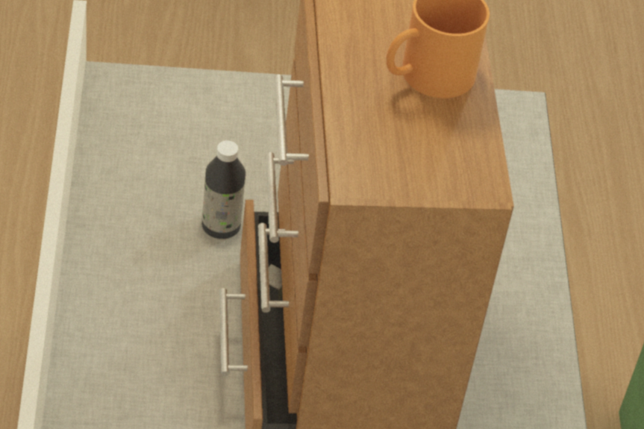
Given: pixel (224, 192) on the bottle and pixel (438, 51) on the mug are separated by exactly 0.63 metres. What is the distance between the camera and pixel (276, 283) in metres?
approx. 2.63 metres
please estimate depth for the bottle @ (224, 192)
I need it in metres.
approx. 2.67 metres
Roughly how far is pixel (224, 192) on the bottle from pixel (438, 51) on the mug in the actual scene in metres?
0.63 metres
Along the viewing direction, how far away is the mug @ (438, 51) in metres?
approx. 2.12 metres
